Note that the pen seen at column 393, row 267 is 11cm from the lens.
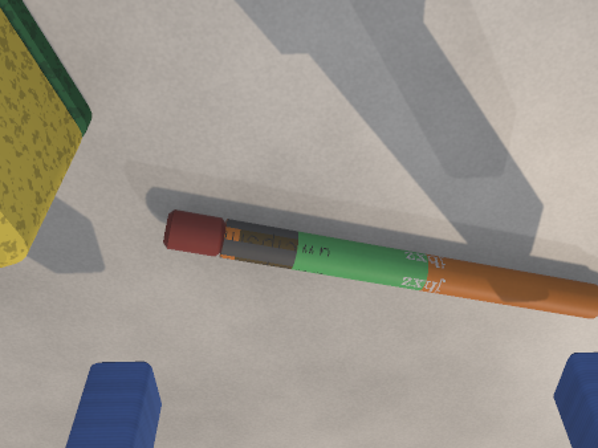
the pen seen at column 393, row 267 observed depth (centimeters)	11
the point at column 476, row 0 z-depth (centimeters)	9
